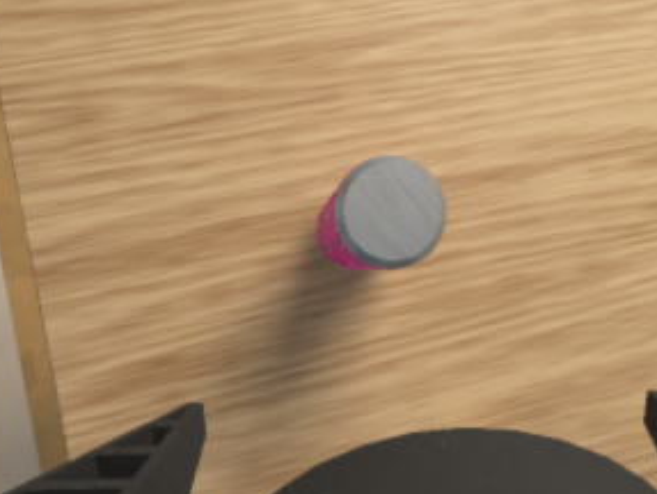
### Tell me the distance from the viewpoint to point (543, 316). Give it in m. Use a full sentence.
The z-distance from the camera to point (543, 316) is 0.43m.

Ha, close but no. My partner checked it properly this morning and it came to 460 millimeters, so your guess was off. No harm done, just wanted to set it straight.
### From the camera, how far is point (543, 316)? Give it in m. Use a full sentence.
The camera is separated from point (543, 316) by 0.46m.

